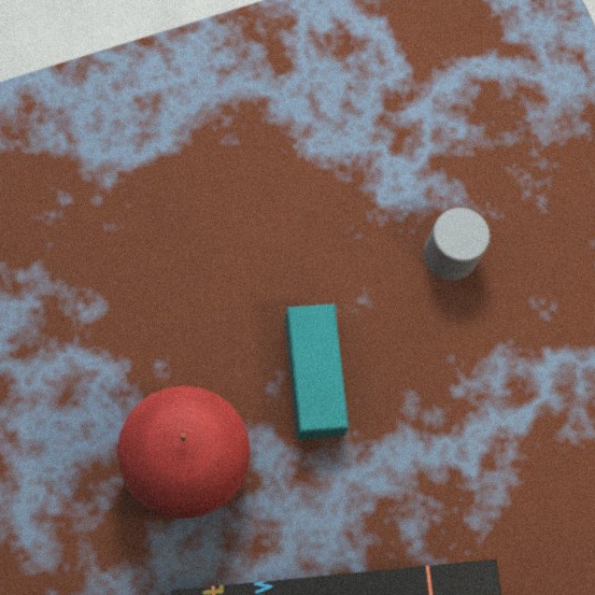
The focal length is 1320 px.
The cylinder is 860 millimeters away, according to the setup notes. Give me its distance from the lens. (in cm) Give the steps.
Depth ≈ 86.0 cm (given)
There's nothing to calculate: the depth is 86.0 cm.
